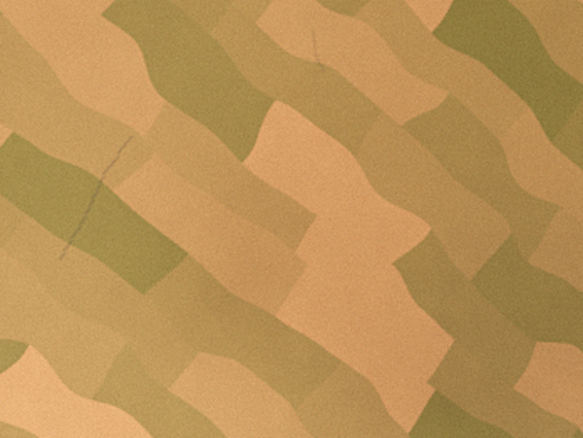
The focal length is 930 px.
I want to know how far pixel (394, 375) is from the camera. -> 192 mm
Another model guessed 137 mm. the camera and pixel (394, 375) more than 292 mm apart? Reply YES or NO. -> NO
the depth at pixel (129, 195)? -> 180 mm
